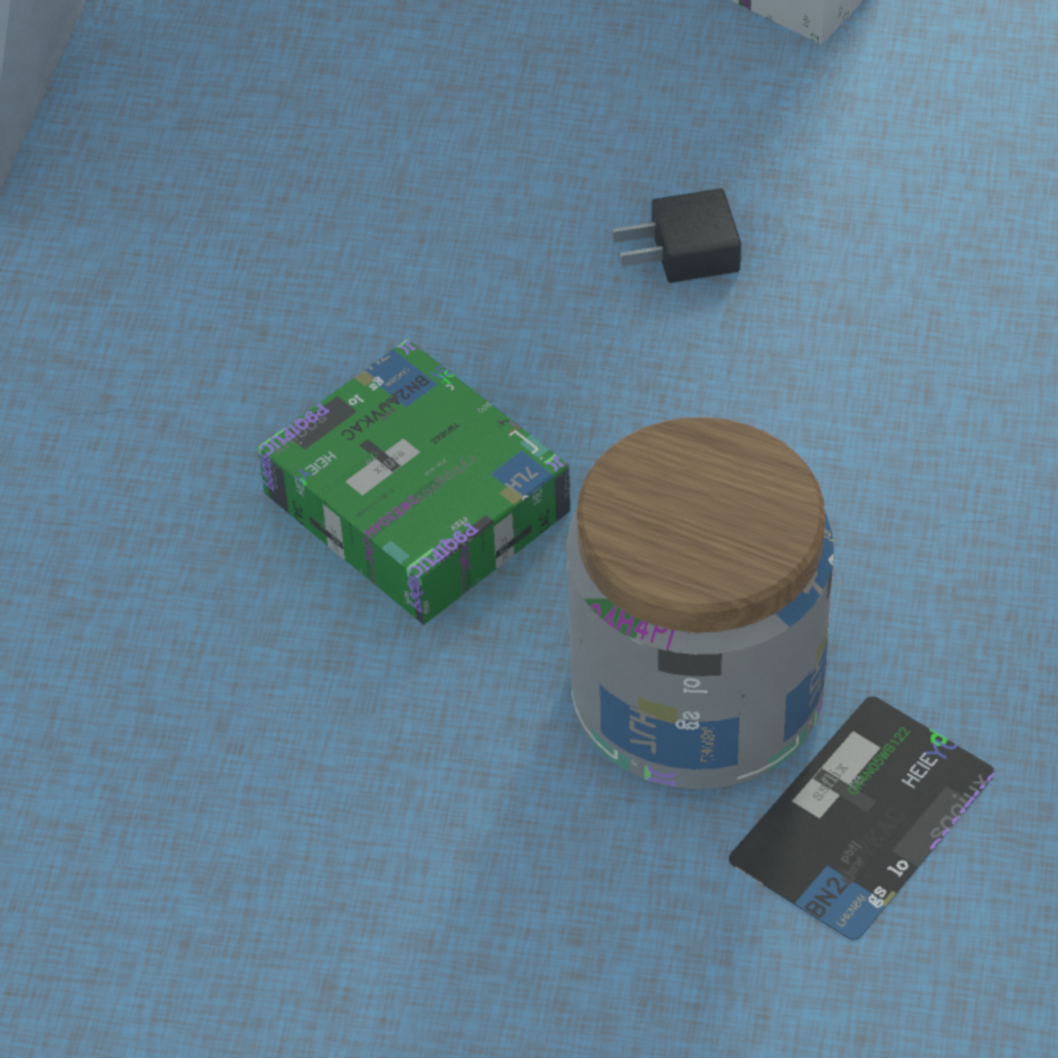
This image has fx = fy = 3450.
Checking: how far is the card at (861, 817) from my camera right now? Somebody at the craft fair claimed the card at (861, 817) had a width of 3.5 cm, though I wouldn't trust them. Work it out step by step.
True size ≈ 5.3 cm
Edge pixels: (805, 769), (920, 864)
Size in the image = √((920 - 805)² + (864 - 769)²) = 149 px
Depth = focal length × true size / size in the image = 3450 × 5.3 / 149 = 122.7 cm
